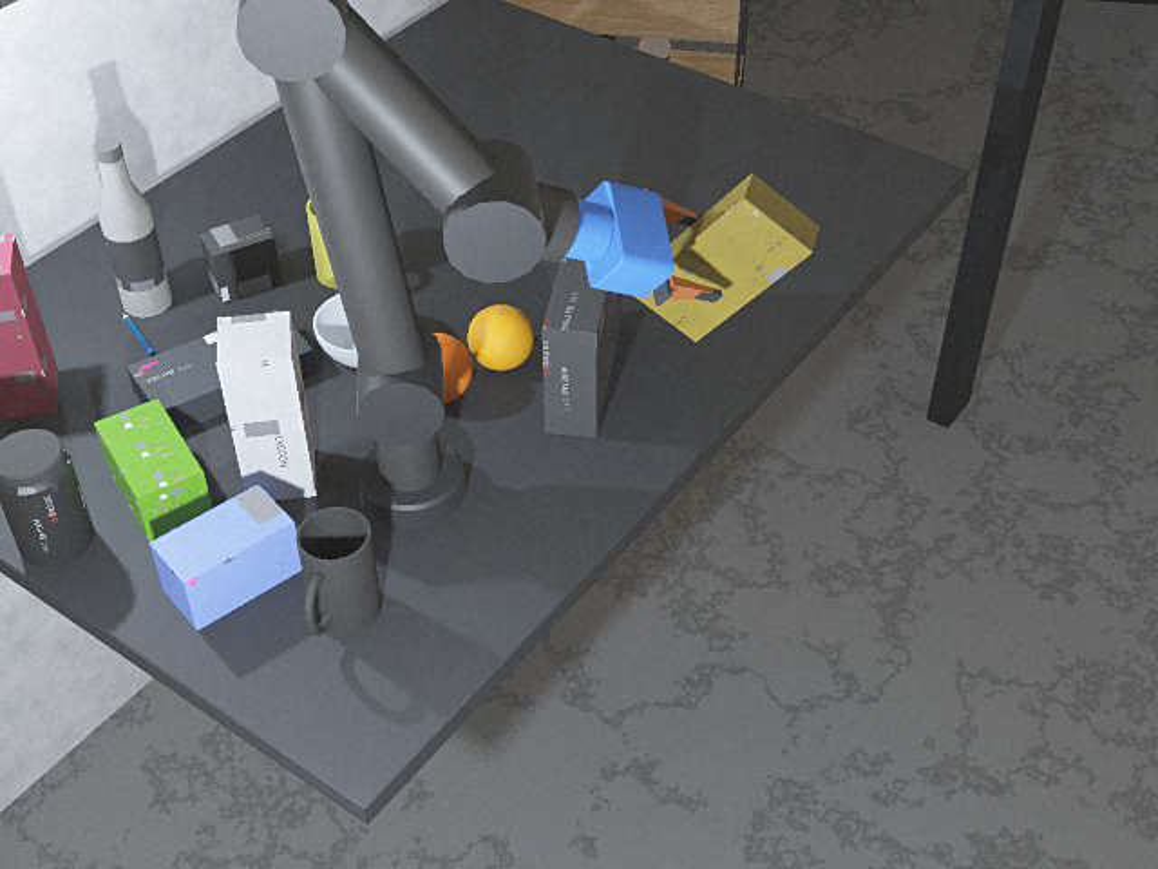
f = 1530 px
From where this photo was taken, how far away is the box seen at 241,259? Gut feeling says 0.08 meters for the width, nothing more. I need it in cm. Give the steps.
Physical size ≈ 8.8 cm
Edges: (206, 269), (275, 248)
Apparent size = sqrt((275 - 206)^2 + (269 - 248)^2) = 72 px
Depth = focal length * physical size / apparent size = 1530 * 8.8 / 72 = 187.0 cm
